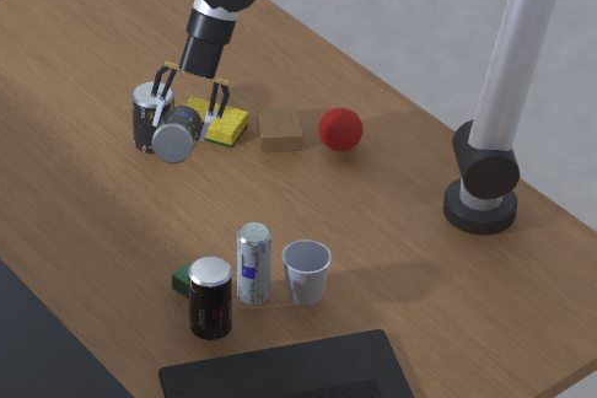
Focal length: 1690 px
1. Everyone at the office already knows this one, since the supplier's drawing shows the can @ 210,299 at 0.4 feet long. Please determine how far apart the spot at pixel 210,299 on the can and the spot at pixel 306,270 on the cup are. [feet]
I get 0.7 feet.
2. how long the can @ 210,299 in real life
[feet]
0.4 feet end to end.
